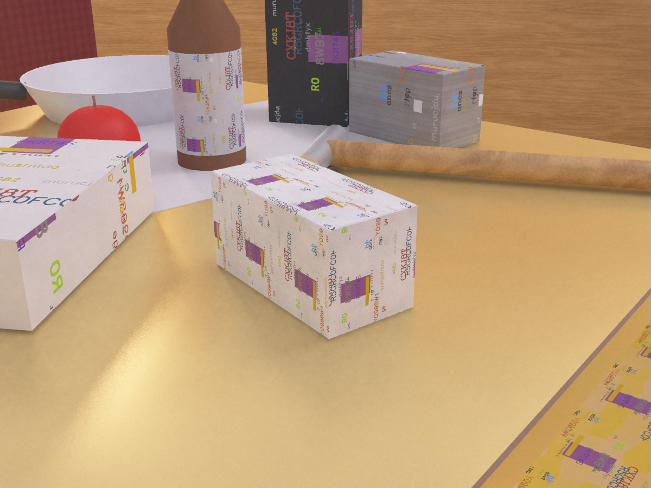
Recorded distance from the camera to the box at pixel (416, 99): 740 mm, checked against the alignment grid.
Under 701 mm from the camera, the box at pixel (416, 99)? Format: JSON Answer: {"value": false}
